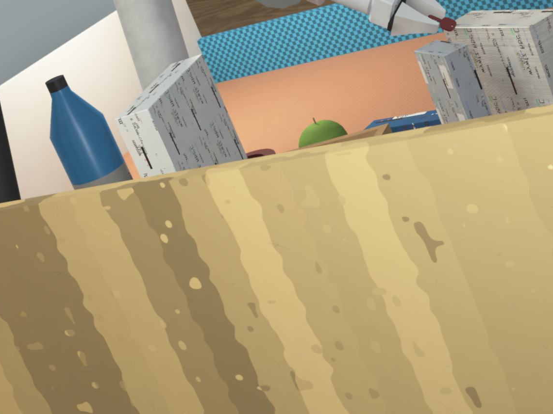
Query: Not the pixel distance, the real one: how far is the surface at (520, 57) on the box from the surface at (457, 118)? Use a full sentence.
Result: In the real scene, the surface at (520, 57) on the box and the surface at (457, 118) are separated by 120 millimetres, point to point.
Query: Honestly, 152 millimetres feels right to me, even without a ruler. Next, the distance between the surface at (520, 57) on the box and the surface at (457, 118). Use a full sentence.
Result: Taking depth into account, the surface at (520, 57) on the box and the surface at (457, 118) are 120 millimetres apart.
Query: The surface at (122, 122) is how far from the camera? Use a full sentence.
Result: The depth of the surface at (122, 122) is 1795 millimetres.
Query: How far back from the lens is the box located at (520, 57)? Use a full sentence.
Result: The depth of the box located at (520, 57) is 1944 millimetres.
